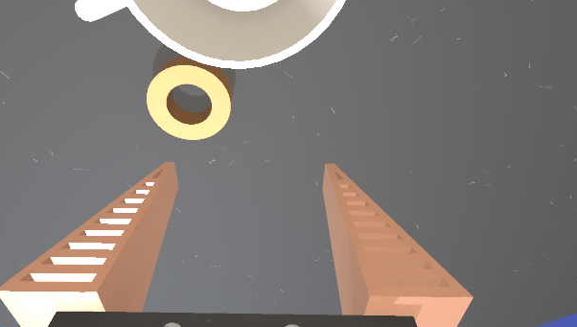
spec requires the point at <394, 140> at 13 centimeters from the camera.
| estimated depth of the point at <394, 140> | 28 centimeters |
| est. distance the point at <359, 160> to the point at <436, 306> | 20 centimeters |
